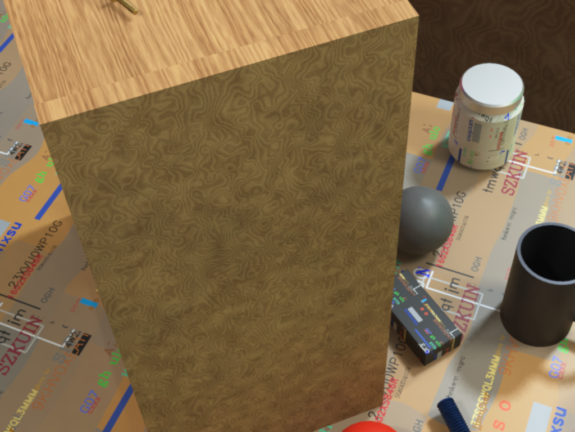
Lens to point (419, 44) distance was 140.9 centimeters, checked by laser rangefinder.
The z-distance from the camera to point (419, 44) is 140.9 centimeters.
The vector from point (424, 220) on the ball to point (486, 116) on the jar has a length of 13.2 centimeters.
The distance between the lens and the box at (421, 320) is 82.6 centimeters.
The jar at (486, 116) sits 90.1 centimeters from the camera.
